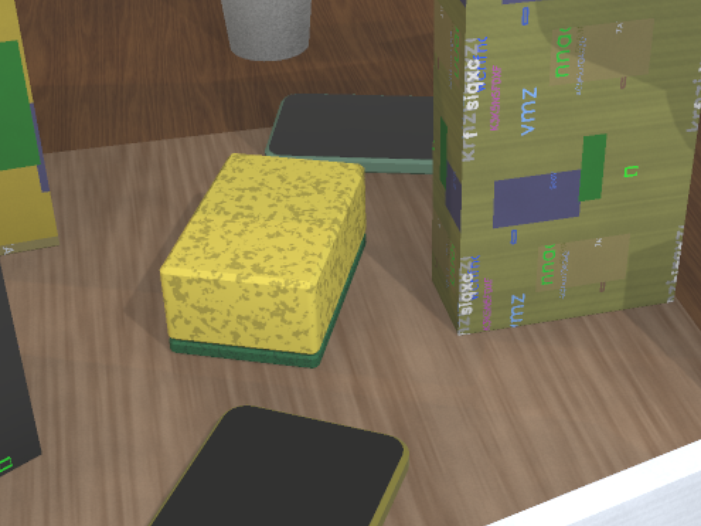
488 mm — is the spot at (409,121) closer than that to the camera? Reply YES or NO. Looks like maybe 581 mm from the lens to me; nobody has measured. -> NO
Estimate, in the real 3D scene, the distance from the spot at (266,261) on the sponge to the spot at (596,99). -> 137 mm
